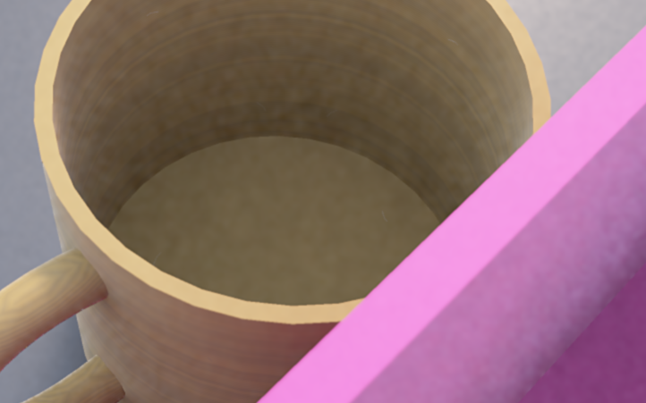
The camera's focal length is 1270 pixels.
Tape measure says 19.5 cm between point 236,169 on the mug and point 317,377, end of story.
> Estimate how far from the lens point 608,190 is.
23 cm.
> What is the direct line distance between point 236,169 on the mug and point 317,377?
19.5 cm.
